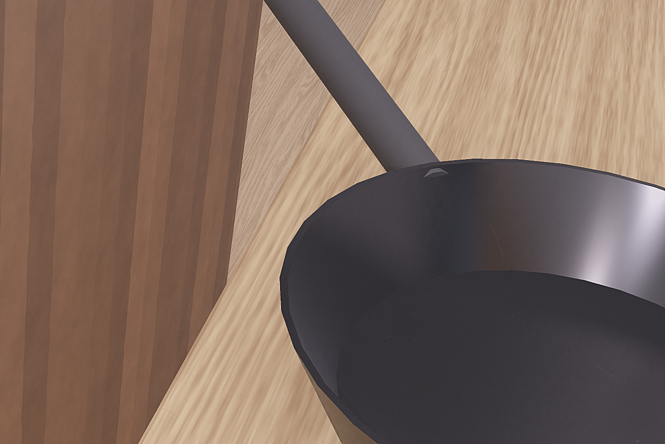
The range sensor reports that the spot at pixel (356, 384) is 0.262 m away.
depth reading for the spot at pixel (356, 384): 0.262 m
